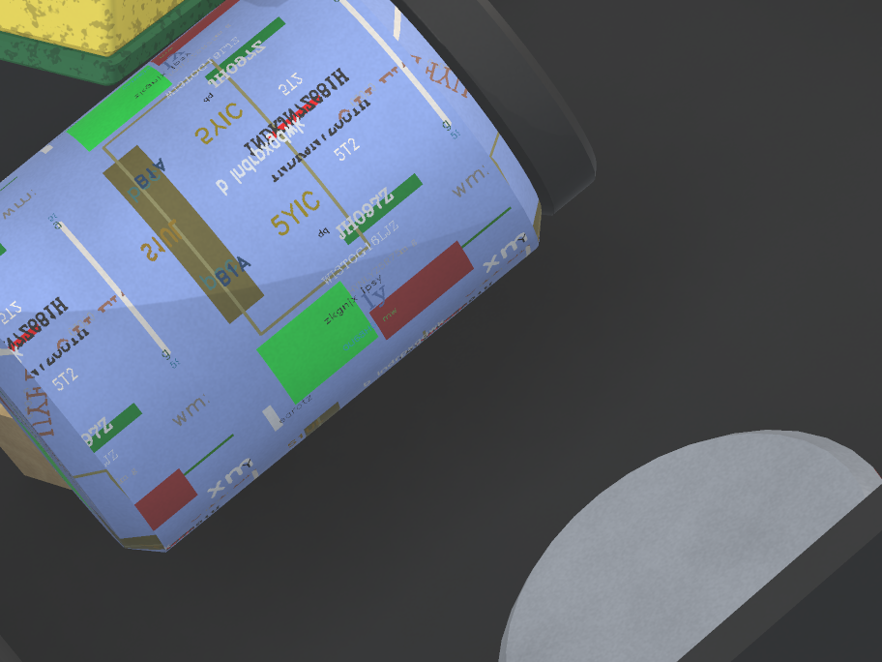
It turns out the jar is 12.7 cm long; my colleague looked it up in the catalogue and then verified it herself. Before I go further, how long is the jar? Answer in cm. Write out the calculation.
Actual size = 12.7 cm (your figure)
There's nothing to calculate: the length is 12.7 cm.
